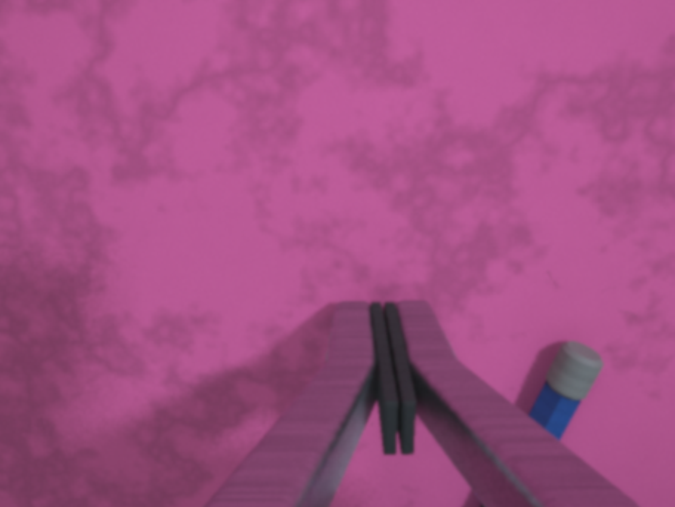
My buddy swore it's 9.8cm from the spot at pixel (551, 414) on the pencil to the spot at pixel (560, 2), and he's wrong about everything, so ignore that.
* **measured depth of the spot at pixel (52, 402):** 13.8cm
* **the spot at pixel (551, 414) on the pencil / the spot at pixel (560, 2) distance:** 9cm
